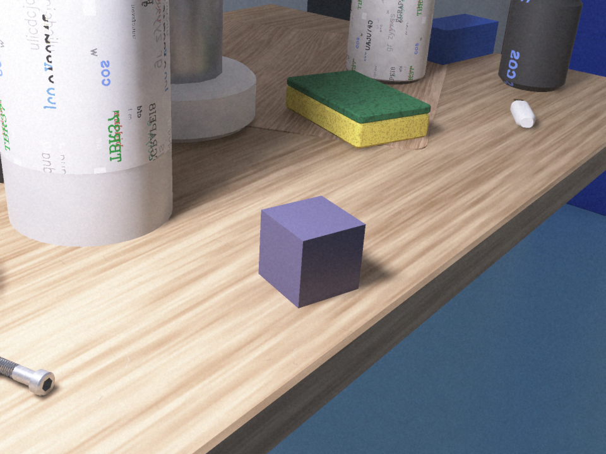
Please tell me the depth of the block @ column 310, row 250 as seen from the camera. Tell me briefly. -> Depth: 13in.
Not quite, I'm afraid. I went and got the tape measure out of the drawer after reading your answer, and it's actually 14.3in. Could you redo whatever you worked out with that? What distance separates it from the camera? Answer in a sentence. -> The depth is 14.3in.
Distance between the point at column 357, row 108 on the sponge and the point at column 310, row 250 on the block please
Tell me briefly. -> Straight line: 9.5in.
